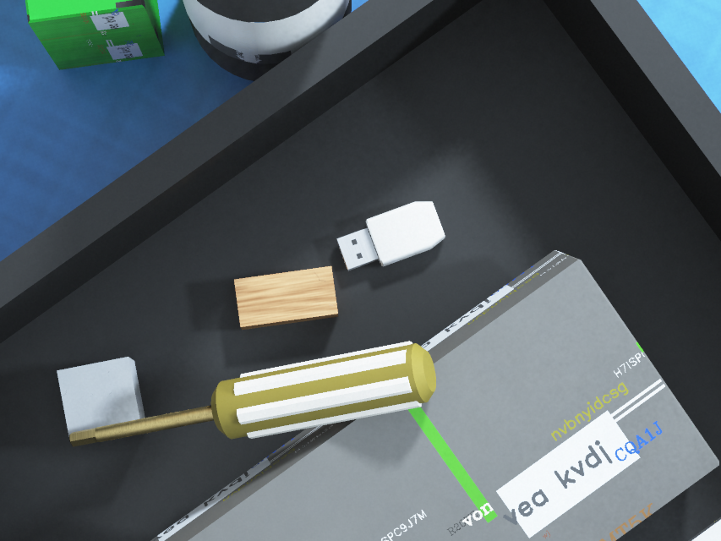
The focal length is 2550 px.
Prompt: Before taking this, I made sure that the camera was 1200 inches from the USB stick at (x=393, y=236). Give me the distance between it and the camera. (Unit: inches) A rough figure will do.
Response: I think there's been a mix-up: it looks like 36 inches, not 1200 inches.

